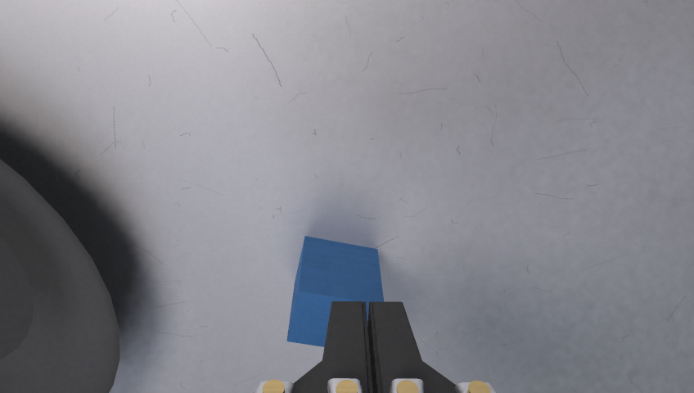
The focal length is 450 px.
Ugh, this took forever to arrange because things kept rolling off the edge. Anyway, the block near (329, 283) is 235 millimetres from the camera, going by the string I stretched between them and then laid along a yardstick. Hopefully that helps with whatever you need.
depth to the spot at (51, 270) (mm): 259
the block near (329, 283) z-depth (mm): 235
